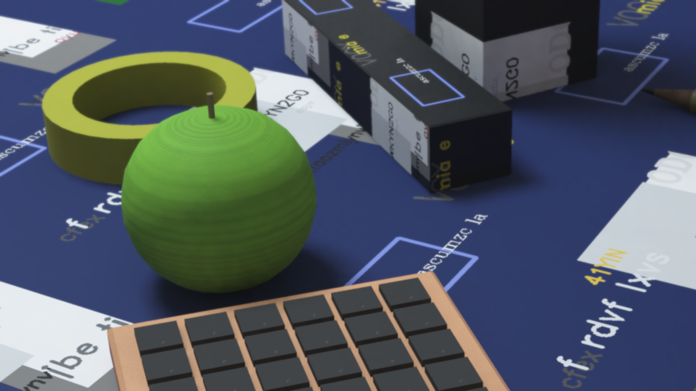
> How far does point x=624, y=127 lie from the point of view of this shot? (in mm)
704 millimeters
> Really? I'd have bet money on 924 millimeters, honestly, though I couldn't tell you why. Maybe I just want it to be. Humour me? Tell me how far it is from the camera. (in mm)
704 millimeters
